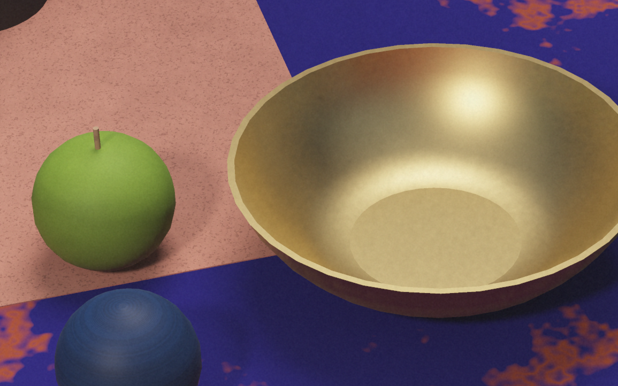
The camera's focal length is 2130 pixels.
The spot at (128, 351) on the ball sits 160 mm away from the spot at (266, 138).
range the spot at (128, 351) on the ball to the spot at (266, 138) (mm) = 160
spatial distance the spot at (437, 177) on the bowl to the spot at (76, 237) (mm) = 170
